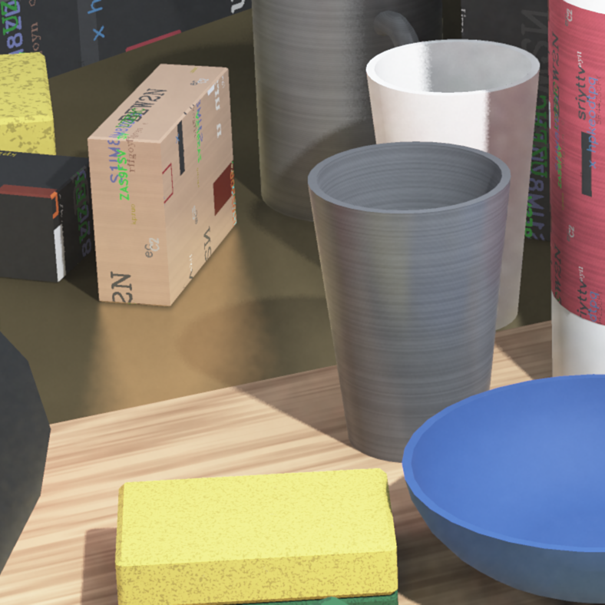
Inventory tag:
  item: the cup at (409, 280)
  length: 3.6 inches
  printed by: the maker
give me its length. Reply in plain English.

Along its longest axis, the cup at (409, 280) measures 3.6 inches.

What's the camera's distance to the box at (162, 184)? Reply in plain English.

In camera coordinates, the box at (162, 184) has a depth of 44.4 inches.

